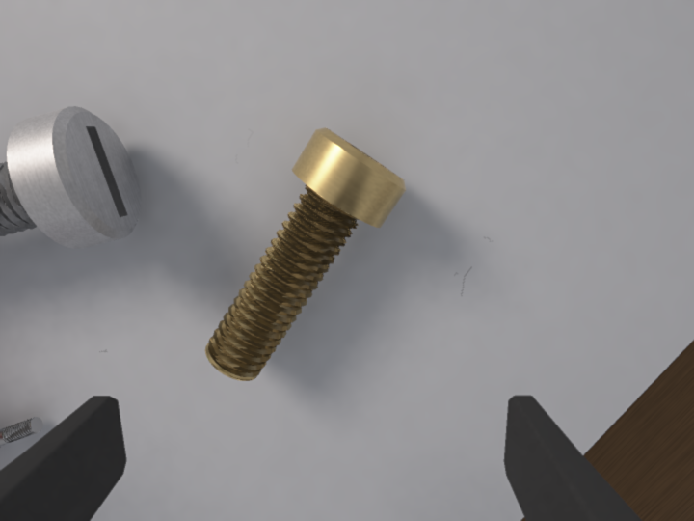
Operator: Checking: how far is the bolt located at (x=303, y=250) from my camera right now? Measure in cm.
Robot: 13.3 cm
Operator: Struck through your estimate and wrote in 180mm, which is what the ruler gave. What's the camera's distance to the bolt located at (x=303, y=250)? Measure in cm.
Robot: 18 cm
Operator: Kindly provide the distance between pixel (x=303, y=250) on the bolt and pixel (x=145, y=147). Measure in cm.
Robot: 8.7 cm
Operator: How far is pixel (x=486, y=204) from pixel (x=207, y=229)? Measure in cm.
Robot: 12.5 cm
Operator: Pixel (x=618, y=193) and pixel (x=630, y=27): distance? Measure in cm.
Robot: 6.6 cm
